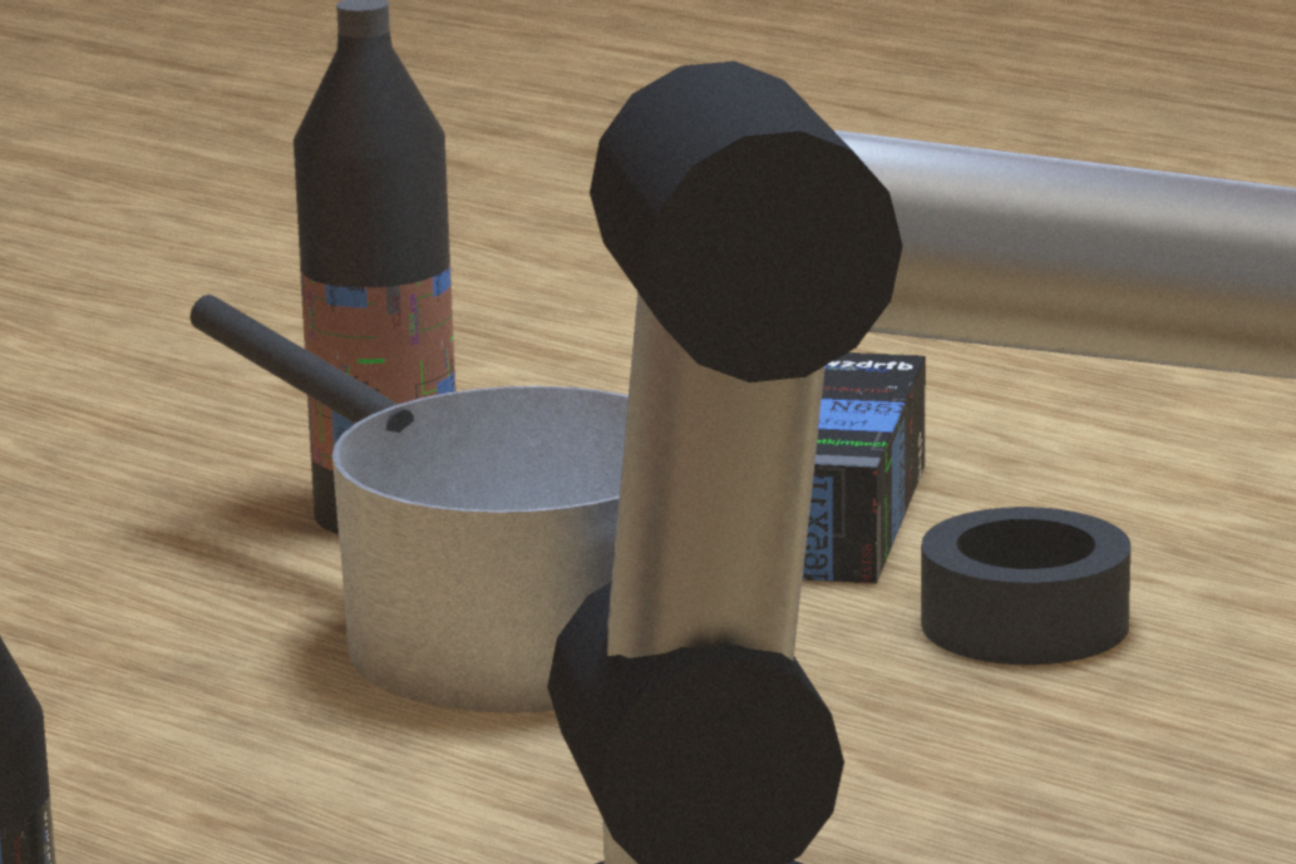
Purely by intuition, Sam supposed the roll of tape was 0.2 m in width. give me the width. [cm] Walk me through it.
Depth ≈ 223.2 cm
Opposite edges: (921, 585), (1129, 585)
Size in pixels = 1129 − 921 = 208 px
Focal length ≈ 4110 px
Real size = depth × size in pixels ÷ focal length = 223.2 × 208 ÷ 4110 = 11.3 cm
